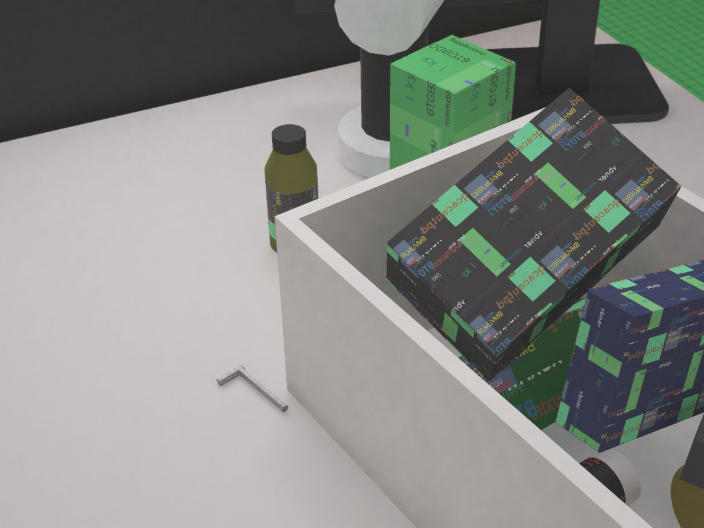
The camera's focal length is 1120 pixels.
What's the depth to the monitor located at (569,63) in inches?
Approx. 48.2 in.
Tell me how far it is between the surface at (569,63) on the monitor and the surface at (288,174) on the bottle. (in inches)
Approx. 15.9 in.
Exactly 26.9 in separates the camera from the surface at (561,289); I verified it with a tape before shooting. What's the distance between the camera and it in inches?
26.9 in.
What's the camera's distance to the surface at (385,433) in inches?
Approx. 29.2 in.
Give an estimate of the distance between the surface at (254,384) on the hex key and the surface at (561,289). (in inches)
Approx. 11 in.
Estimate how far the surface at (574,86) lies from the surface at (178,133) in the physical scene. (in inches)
Approx. 16.5 in.
